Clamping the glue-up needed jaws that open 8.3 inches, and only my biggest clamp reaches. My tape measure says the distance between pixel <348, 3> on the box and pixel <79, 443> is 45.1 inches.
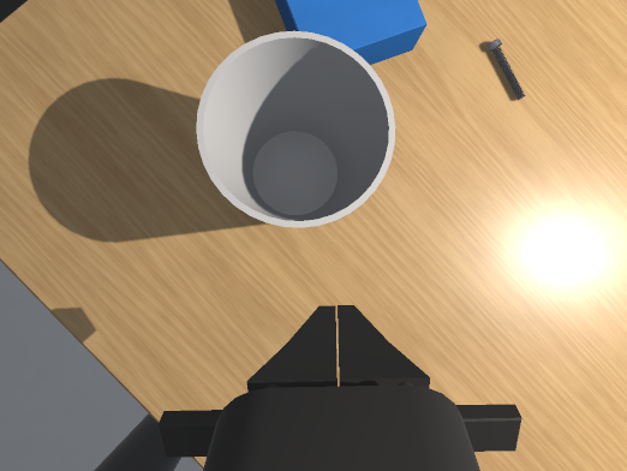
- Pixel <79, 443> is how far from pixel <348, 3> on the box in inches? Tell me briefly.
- 45.1 inches
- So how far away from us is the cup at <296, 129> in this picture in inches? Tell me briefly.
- Depth: 14.5 inches.
